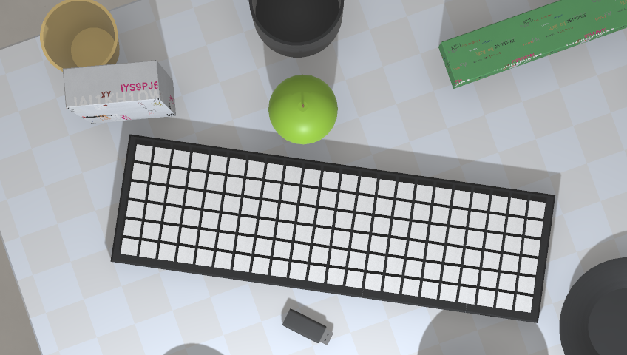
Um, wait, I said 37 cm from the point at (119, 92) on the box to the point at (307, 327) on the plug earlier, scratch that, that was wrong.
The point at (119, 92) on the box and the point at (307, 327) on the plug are 32 cm apart.
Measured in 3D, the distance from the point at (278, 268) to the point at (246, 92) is 18 cm.
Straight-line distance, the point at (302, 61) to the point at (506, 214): 26 cm.
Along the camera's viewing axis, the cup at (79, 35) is 165 cm out.
